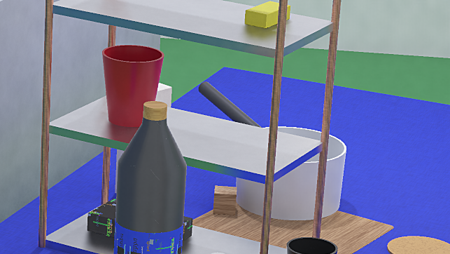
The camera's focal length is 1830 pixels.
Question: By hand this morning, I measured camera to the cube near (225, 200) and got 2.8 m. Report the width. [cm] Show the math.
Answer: Depth = 280.0 cm (from the question)
Opposite edges: (214, 199), (235, 201)
Size in the image = √((235 - 214)² + (201 - 199)²) = 21 px
Actual size = depth · size in the image / focal length = 280.0 · 21 / 1830 = 3.2 cm
